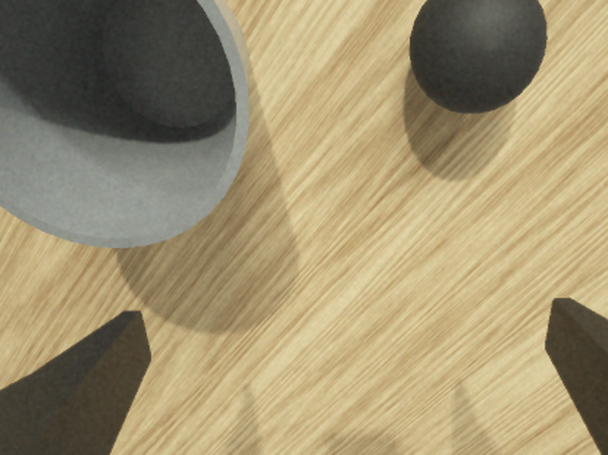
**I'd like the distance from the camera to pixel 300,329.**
approximately 248 mm

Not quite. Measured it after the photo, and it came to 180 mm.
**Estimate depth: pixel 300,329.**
180 mm

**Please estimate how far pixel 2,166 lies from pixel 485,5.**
approximately 102 mm

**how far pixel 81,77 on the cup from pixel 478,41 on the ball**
approximately 94 mm

